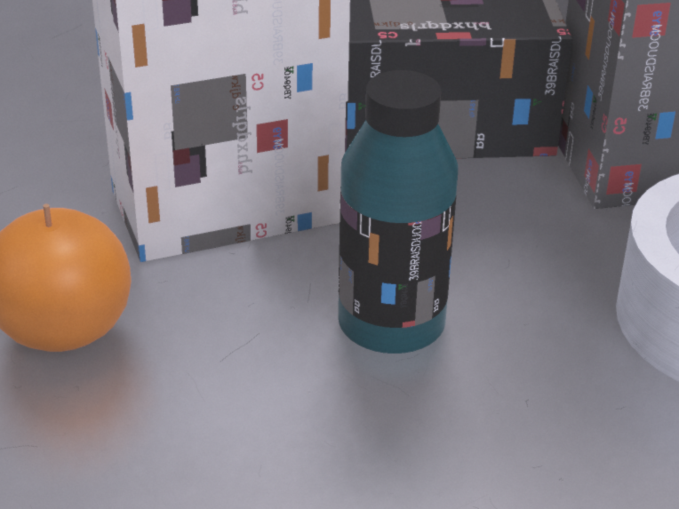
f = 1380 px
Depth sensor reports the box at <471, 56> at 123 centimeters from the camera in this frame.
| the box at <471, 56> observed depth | 123 centimeters |
